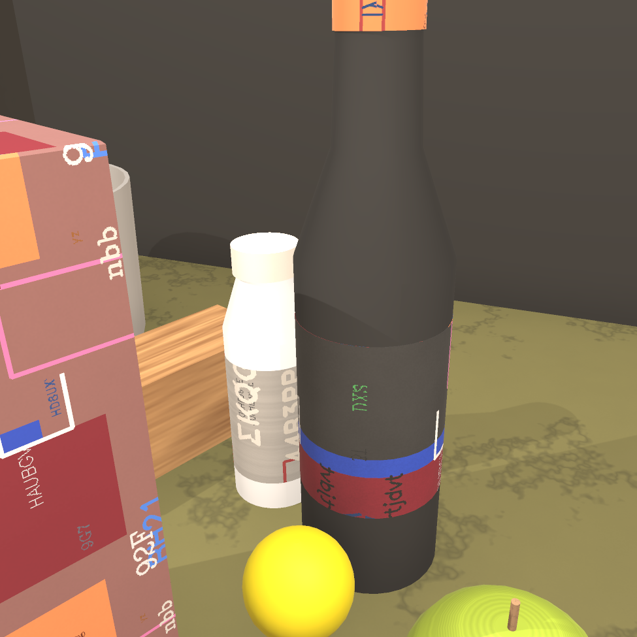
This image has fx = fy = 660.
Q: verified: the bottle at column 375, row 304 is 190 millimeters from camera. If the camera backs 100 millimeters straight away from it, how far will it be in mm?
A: 290
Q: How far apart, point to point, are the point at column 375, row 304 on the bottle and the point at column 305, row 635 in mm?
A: 103
